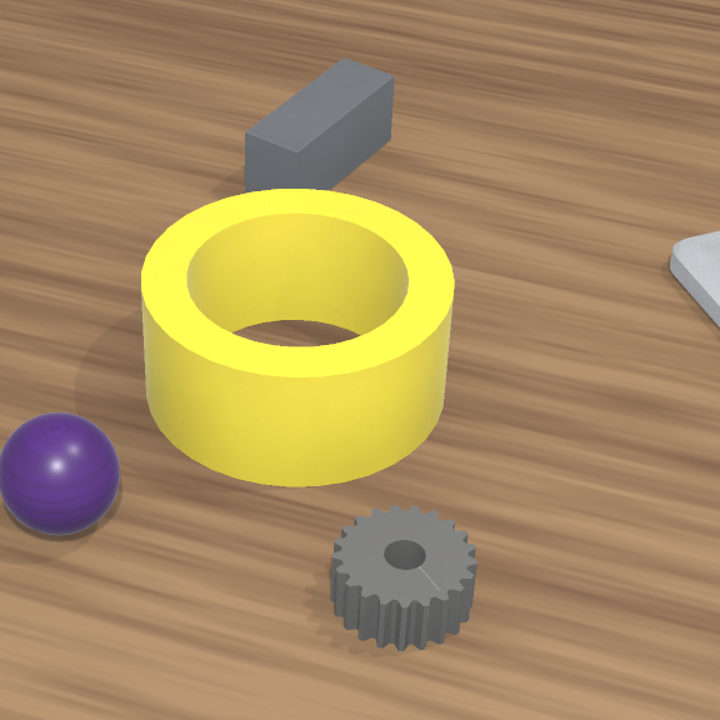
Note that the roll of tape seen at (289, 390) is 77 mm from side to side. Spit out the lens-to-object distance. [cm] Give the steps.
Real span = 7.7 cm (from the question)
Edge pixels: (144, 338), (449, 338)
Apparent span = 449 - 144 = 305 px
Focal length ≈ 1890 px
Distance = focal length × real span / apparent span = 1890 × 7.7 / 305 = 47.7 cm
